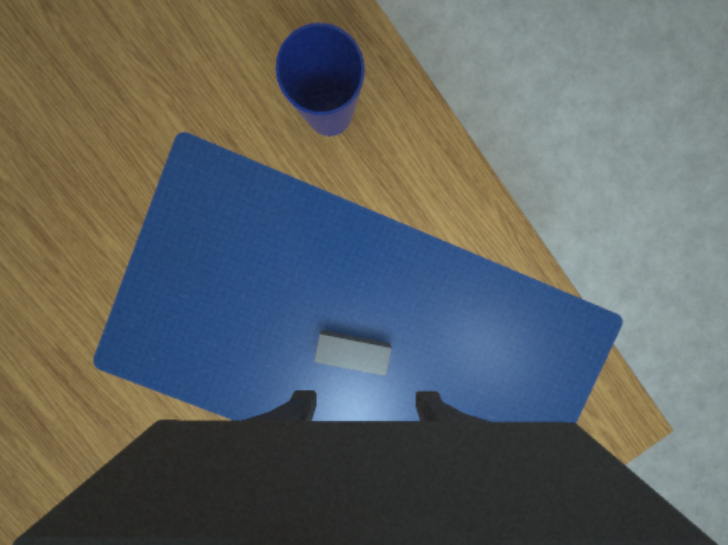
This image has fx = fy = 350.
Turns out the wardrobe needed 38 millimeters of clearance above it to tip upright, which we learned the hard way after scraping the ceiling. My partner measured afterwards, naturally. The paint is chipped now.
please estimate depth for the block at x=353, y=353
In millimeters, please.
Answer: That's 431 millimeters.
